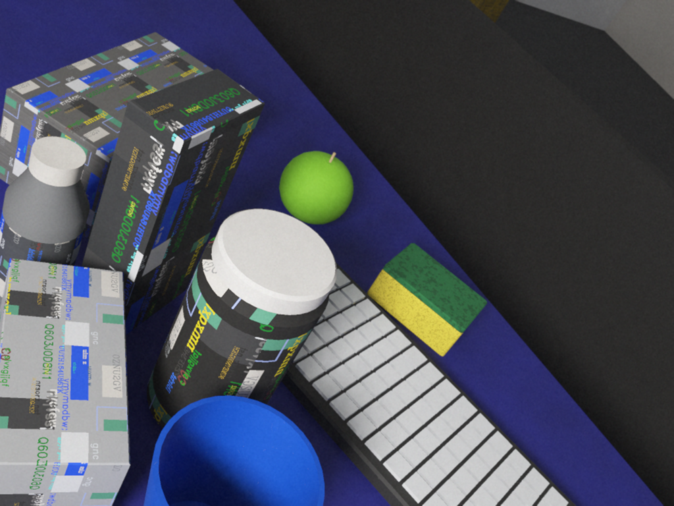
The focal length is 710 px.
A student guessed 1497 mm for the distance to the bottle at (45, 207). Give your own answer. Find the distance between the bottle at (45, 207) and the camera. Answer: It's 421 mm away.
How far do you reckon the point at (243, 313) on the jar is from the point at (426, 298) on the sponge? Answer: About 265 mm.
